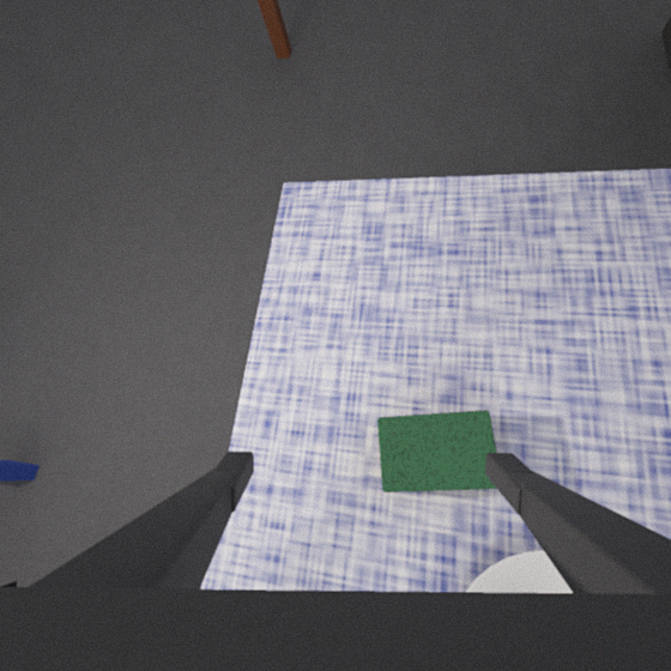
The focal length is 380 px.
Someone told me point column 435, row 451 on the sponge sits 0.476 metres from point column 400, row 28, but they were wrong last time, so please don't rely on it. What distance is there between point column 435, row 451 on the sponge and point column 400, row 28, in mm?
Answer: 1852
